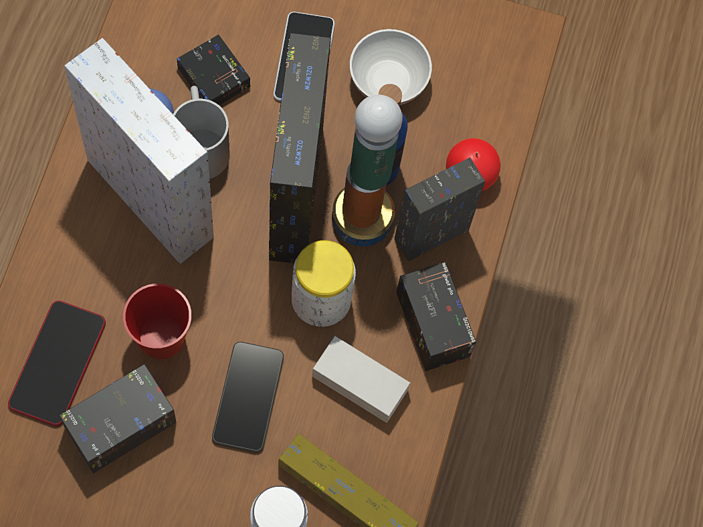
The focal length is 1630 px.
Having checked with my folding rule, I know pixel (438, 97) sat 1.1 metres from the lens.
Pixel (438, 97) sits 1.1 metres from the camera.
